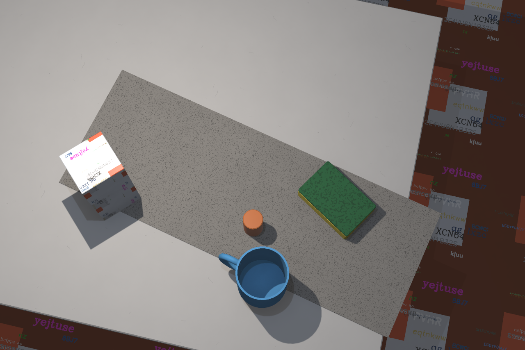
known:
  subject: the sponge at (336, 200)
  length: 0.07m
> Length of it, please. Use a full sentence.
Along its longest axis, the sponge at (336, 200) measures 0.07m.
